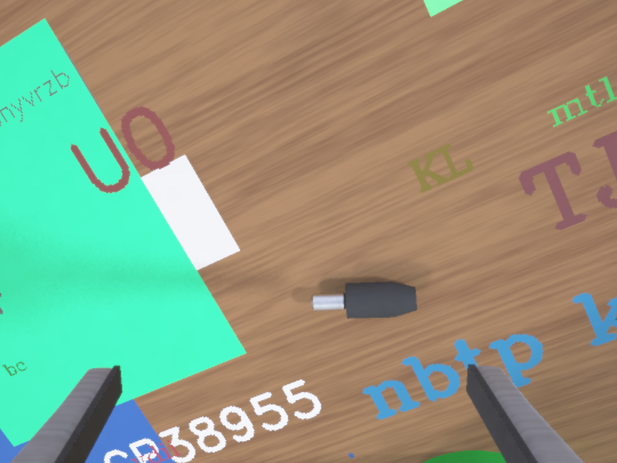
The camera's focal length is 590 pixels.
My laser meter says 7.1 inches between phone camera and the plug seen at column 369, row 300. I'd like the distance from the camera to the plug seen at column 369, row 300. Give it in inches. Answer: 7.1 inches
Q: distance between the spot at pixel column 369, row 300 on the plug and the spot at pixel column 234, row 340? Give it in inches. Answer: 2 inches
